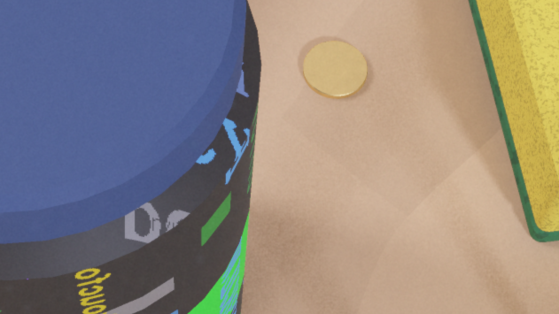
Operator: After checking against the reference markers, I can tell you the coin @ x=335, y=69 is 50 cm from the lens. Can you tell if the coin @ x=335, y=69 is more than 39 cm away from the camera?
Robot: yes
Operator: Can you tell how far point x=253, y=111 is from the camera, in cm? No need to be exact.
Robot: 30
